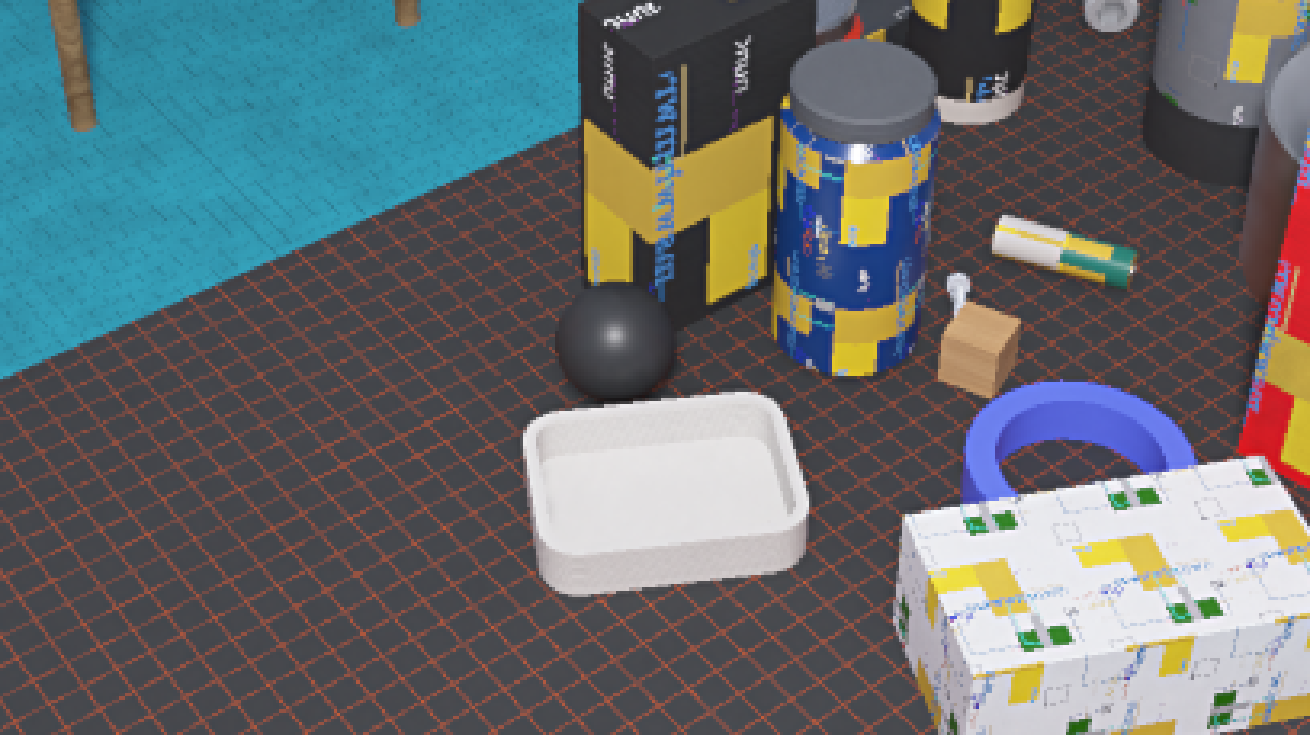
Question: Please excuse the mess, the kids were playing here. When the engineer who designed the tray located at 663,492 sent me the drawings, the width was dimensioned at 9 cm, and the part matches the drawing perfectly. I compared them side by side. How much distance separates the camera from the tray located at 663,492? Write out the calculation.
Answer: Physical span ≈ 9.0 cm (your figure)
Edges: (531, 508), (802, 475)
Apparent span = √((802 − 531)² + (508 − 475)²) = 273 px
Focal length ≈ 2290 px
Depth = focal length × physical span ÷ apparent span = 2290 × 9.0 ÷ 273 = 75.5 cm
